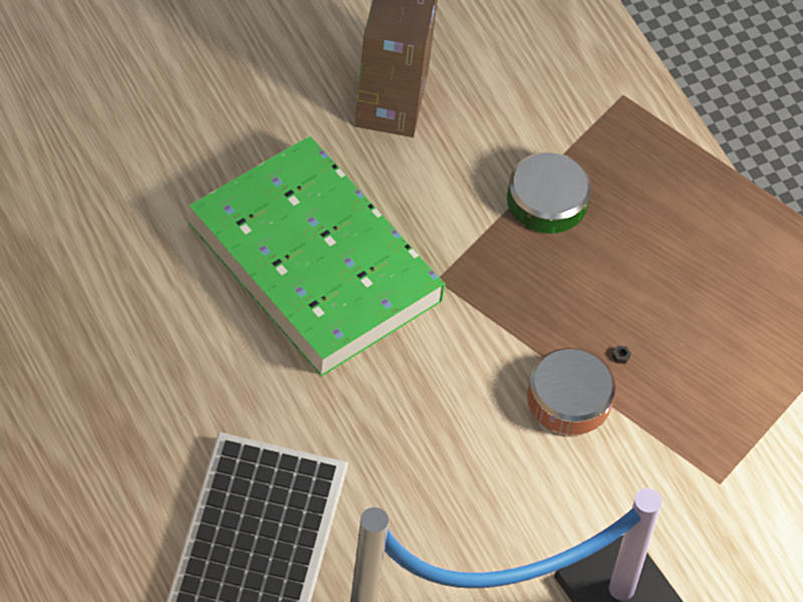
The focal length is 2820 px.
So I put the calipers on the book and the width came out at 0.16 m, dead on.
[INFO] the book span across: 0.16 m
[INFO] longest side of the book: 0.23 m
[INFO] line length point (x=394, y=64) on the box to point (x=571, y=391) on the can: 0.39 m
